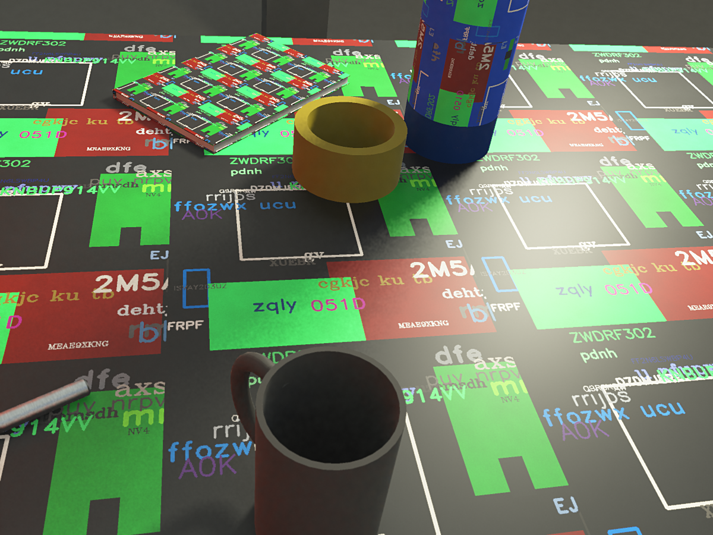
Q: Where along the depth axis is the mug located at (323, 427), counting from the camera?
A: Roughly 37.1 cm from the viewpoint.
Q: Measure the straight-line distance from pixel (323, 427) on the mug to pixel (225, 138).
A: My estimate is 34.1 cm.
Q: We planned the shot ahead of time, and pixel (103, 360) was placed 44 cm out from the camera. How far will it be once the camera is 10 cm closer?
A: That would be 34 cm.
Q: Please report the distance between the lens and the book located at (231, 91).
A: Depth: 69.3 cm.
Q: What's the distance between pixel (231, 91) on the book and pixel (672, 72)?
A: 55 cm
